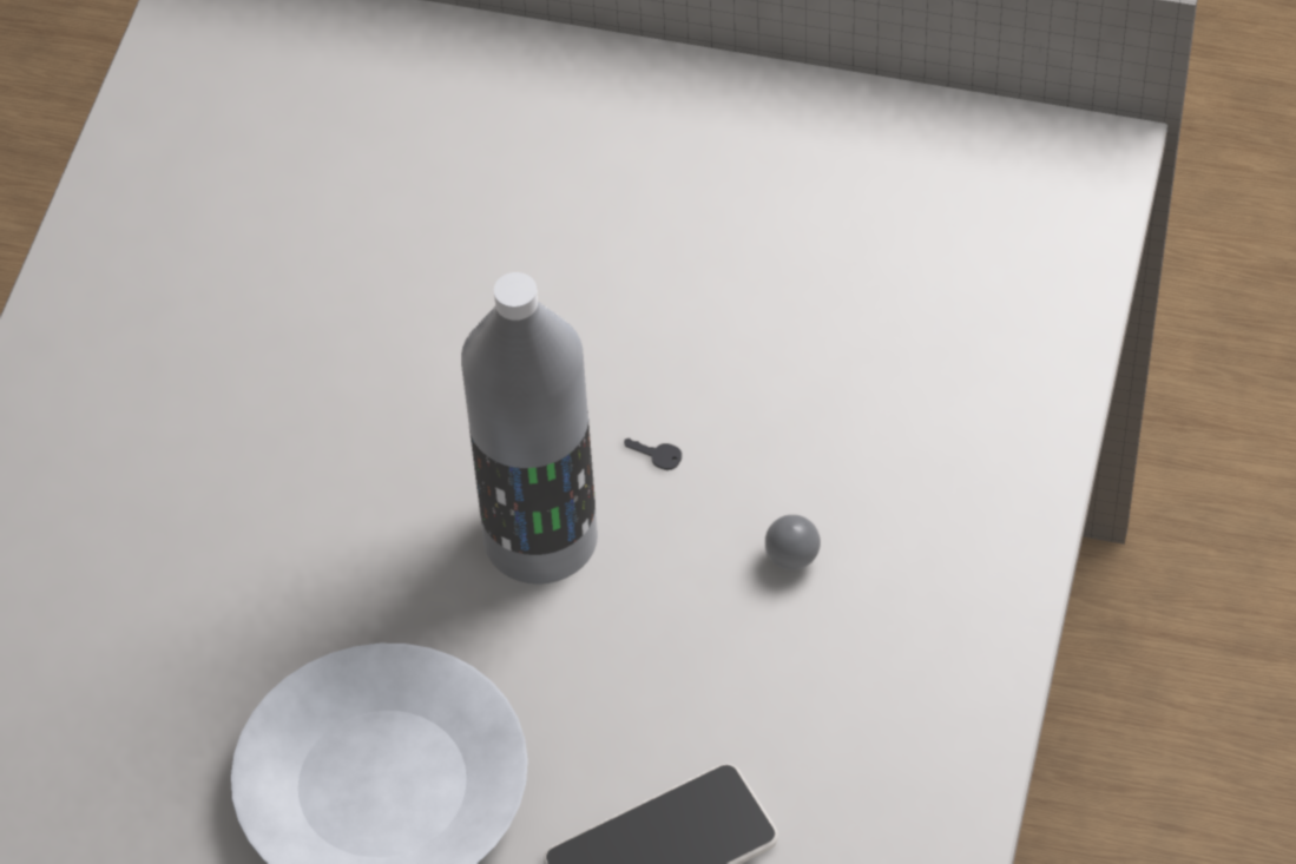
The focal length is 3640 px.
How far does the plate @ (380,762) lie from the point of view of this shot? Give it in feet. 8.8 ft
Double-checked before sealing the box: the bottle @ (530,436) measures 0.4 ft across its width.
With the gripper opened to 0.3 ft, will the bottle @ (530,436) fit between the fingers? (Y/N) N
